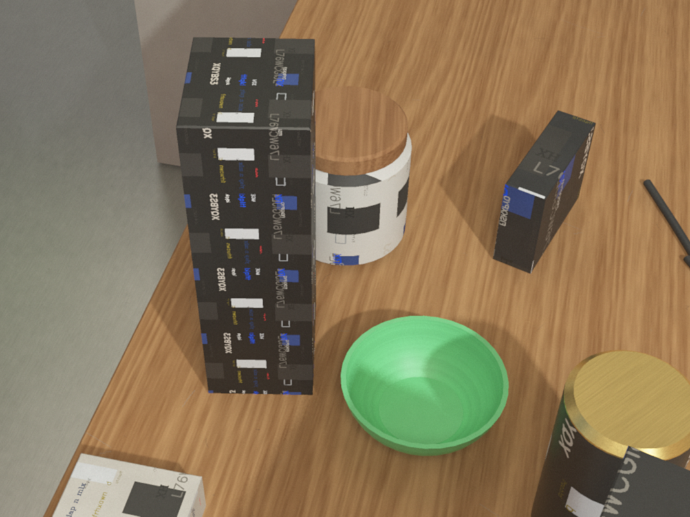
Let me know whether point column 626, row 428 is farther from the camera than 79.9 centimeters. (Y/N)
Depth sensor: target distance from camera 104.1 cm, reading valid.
Y
